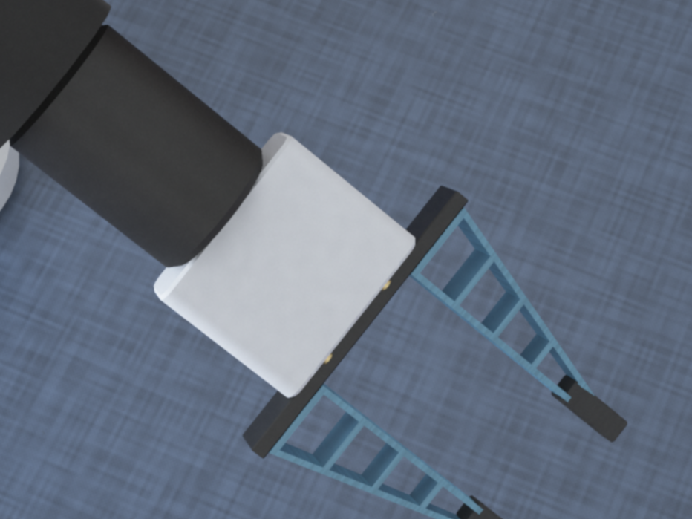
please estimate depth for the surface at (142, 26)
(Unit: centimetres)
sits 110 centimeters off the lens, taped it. 110 centimeters.
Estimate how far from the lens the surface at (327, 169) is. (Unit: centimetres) Approximately 64.3 centimeters.
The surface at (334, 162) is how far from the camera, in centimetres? Approximately 105.6 centimeters.
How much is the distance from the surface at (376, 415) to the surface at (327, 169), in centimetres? Approximately 36.4 centimeters.
